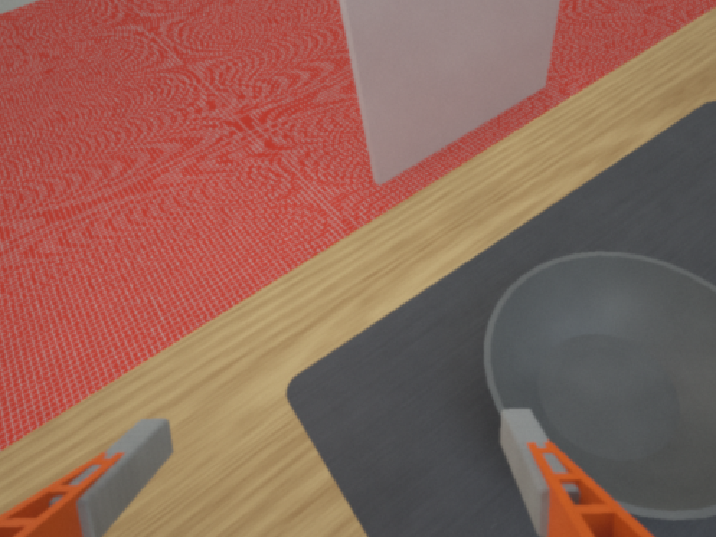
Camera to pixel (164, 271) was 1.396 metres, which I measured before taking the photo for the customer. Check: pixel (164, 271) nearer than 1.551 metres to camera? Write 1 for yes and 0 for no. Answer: 1
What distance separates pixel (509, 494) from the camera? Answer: 0.178 metres.
